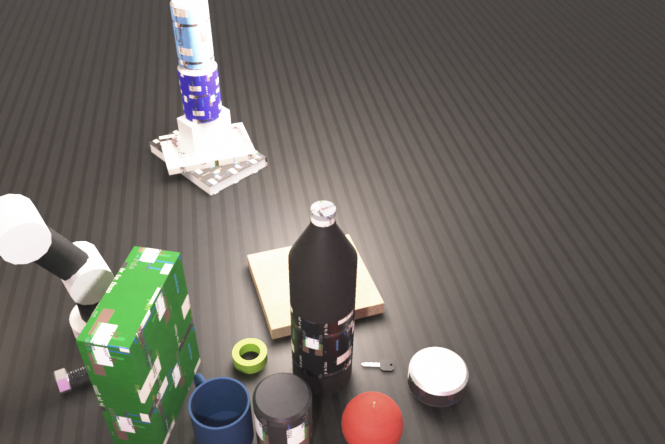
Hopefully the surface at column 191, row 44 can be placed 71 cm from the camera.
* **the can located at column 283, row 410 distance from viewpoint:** 80 cm
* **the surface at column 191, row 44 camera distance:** 118 cm
